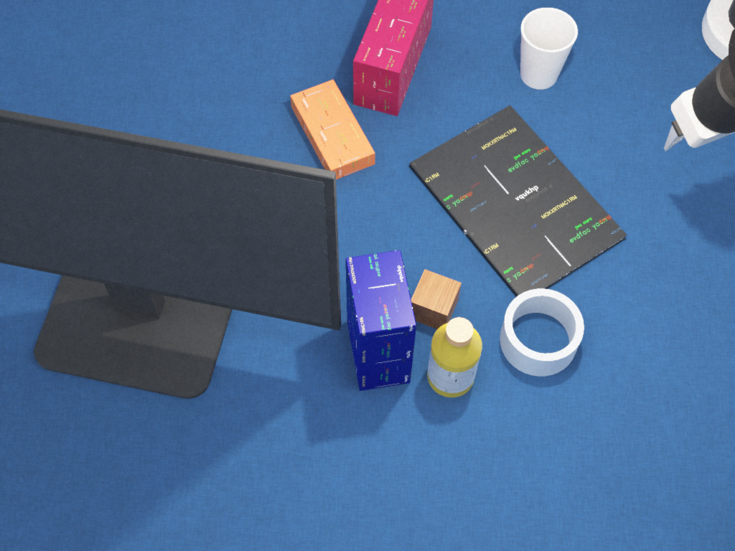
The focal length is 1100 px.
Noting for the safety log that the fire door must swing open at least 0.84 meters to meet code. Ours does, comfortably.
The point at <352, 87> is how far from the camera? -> 1.53 meters.
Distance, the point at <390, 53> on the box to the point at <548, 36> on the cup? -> The distance is about 0.23 meters.
